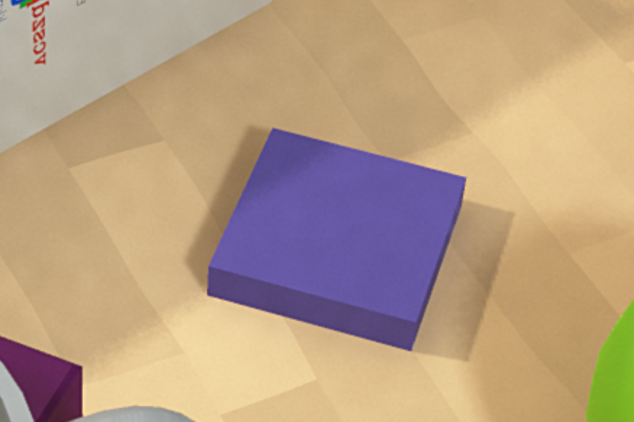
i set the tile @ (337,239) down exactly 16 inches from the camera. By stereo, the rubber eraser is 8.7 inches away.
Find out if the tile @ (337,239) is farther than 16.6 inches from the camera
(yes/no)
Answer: no
